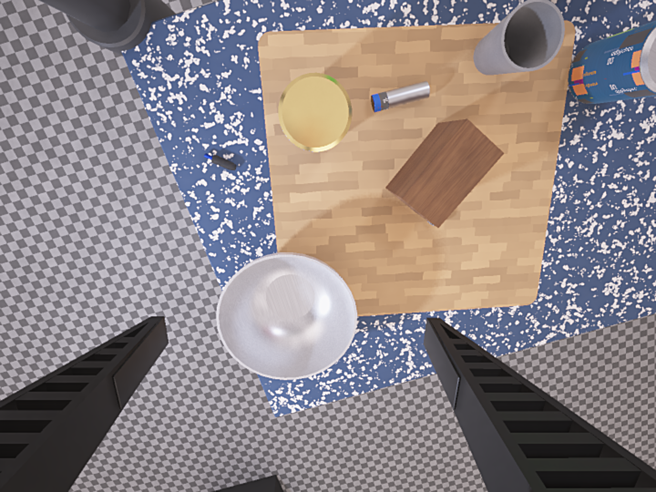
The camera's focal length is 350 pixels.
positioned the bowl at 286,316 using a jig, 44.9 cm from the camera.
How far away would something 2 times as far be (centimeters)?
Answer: 89.8
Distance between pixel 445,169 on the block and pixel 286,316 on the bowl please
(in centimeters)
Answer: 26.2
